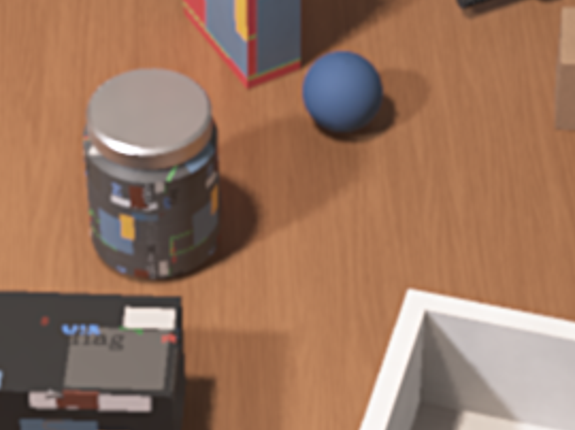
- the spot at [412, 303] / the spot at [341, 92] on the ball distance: 0.7 feet
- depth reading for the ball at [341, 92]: 4.8 feet
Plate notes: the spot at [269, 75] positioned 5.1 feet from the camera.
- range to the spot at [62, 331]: 4.3 feet
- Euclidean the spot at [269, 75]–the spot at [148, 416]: 1.1 feet
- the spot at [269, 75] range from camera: 5.1 feet
